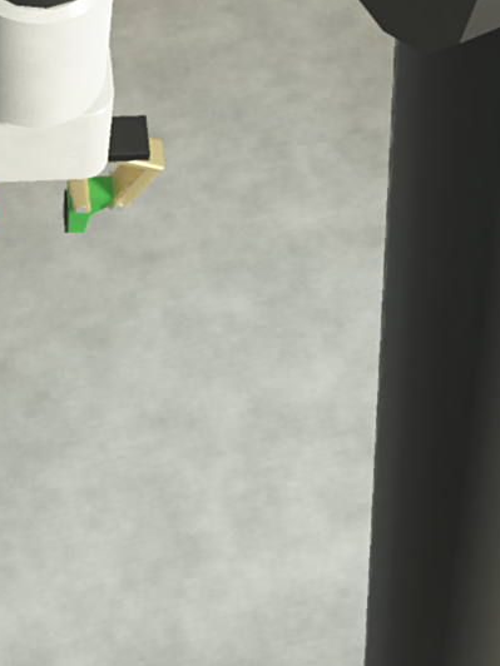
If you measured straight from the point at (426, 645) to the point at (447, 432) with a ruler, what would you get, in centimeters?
around 9 cm
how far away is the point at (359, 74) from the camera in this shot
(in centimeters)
around 212 cm
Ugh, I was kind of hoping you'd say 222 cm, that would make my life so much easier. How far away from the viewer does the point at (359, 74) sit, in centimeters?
around 212 cm
